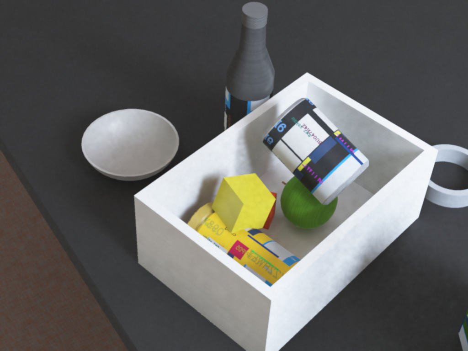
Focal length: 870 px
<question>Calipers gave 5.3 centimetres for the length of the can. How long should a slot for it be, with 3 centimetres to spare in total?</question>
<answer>8.3 centimetres.</answer>
